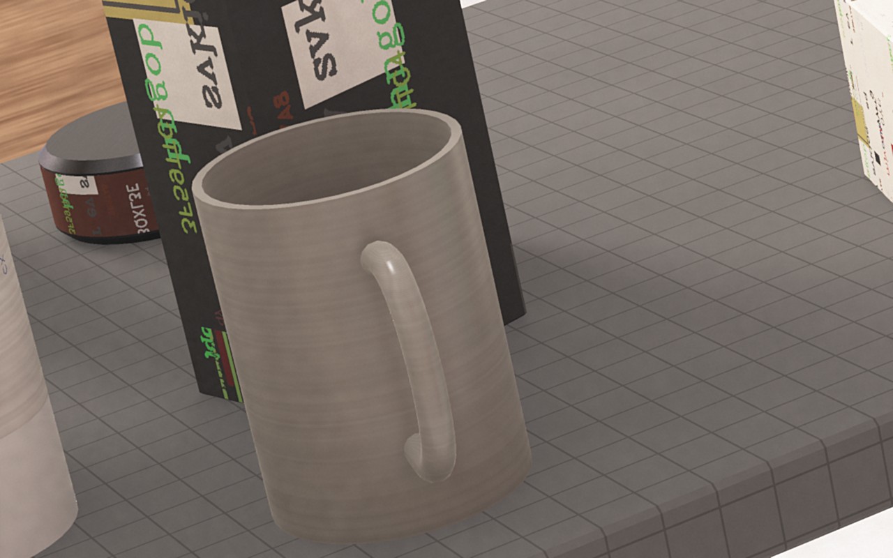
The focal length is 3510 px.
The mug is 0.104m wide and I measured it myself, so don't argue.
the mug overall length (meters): 0.173
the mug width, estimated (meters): 0.104
